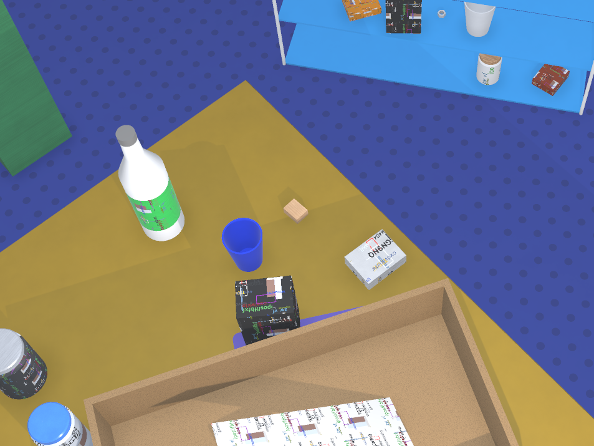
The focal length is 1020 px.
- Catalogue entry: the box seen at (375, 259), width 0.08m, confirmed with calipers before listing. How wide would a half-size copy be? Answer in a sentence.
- Going by the figure you gave, it's 0.04m.
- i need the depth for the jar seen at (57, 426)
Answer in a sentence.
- The distance from the camera to the jar seen at (57, 426) is 1.35m.
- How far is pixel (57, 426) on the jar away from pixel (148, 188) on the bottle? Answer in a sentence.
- In the real scene, pixel (57, 426) on the jar and pixel (148, 188) on the bottle are separated by 0.36m, point to point.
